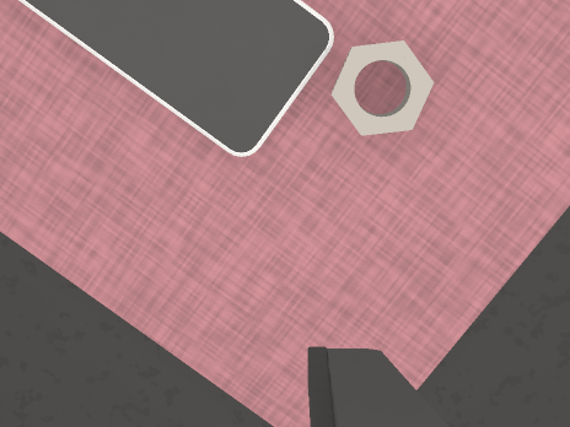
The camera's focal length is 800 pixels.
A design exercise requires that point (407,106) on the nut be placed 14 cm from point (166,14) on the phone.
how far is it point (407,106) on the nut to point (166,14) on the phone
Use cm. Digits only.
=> 11.4
